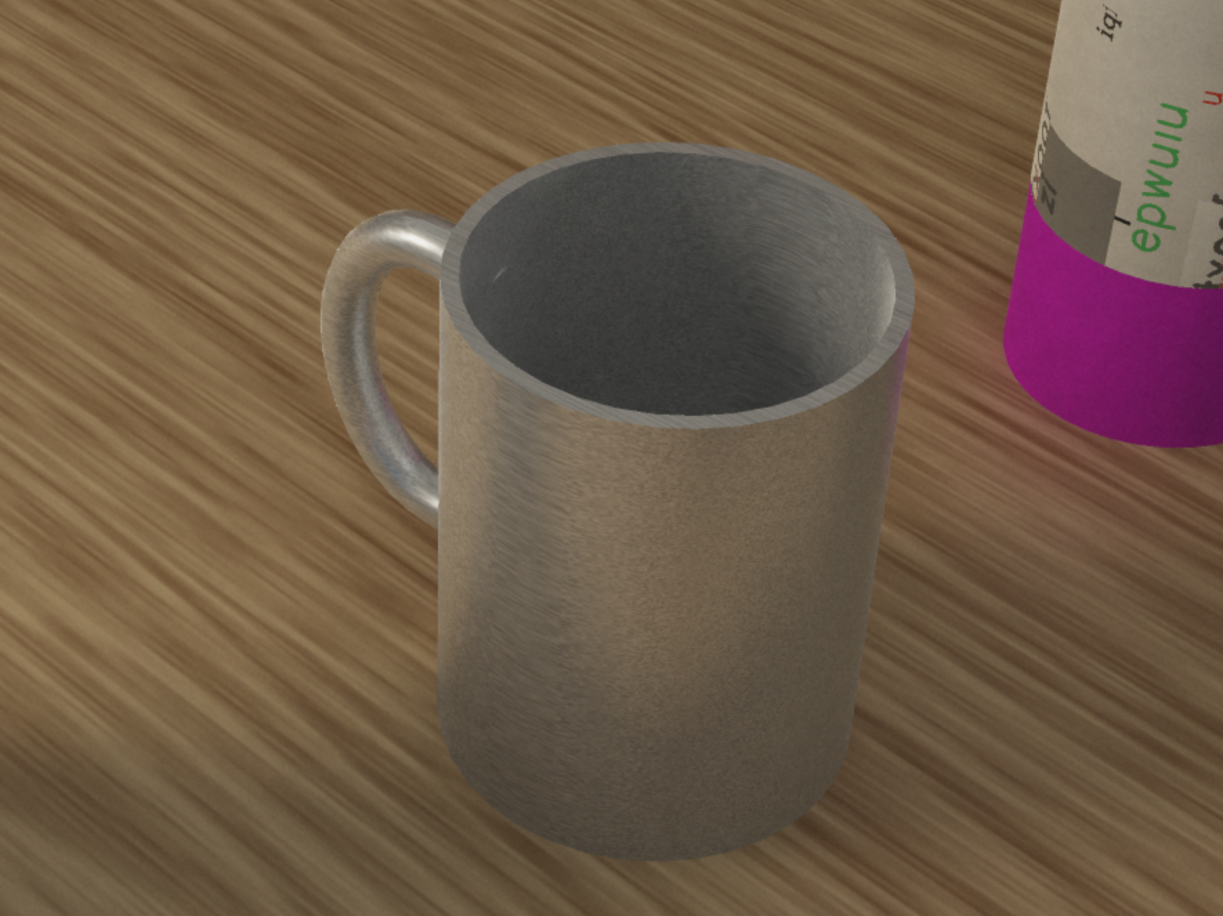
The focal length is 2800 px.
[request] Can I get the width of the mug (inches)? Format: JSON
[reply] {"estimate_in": 3.2}
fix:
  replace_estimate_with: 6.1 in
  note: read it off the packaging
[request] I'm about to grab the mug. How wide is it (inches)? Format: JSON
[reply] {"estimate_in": 6.1}
